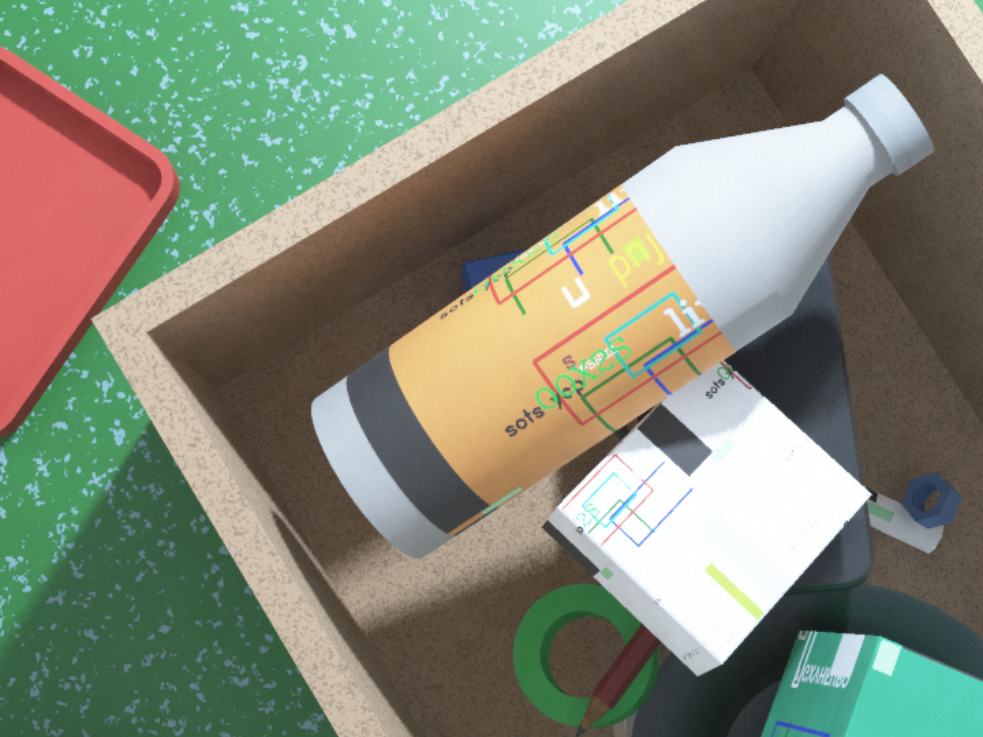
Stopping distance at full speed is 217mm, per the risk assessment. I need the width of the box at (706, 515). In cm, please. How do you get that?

Distance ≈ 49.4 cm
Opposite edges: (621, 604), (792, 425)
Size in the image = √((792 - 621)² + (604 - 425)²) = 248 px
Focal length ≈ 1480 px
Physical size = distance × size in the image / focal length = 49.4 × 248 / 1480 = 8.3 cm
